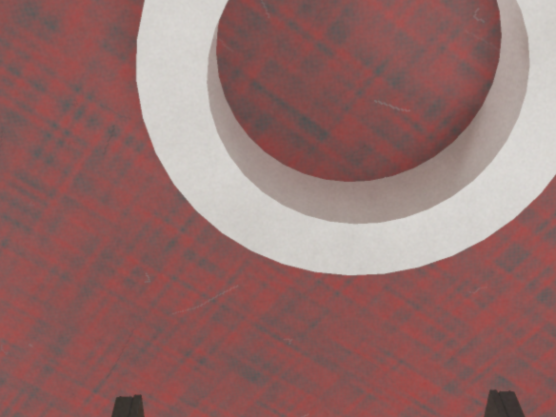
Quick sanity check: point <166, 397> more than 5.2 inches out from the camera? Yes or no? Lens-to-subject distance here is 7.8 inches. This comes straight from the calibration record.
yes

